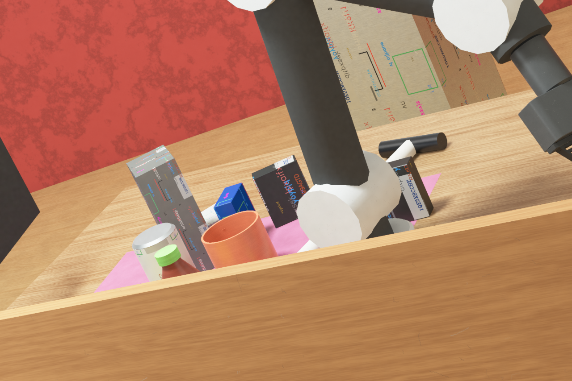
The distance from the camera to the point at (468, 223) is 1.25 m.
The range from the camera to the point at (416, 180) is 2.02 m.
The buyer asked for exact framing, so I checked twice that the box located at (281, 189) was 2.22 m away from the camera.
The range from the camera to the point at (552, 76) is 1.69 m.
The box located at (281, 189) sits 2.22 m from the camera.
